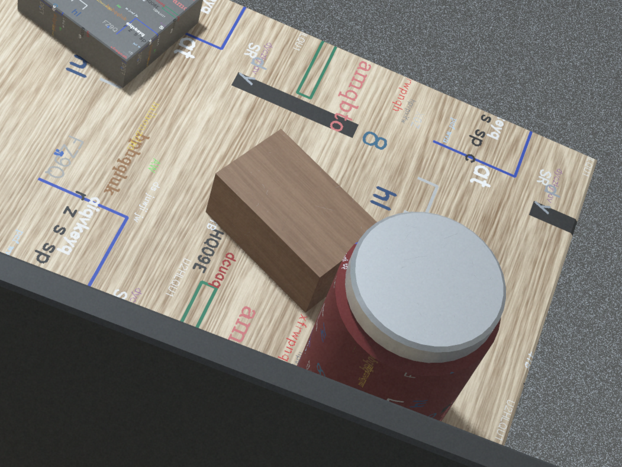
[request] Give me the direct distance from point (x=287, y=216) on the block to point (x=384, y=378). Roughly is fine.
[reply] 0.15 m
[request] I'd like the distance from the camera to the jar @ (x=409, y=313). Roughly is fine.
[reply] Somewhere near 0.67 m.
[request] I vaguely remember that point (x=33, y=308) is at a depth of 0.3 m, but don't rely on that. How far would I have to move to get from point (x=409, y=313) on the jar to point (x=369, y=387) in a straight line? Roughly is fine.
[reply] ~0.05 m
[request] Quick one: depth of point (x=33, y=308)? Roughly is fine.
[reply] 0.32 m or so.
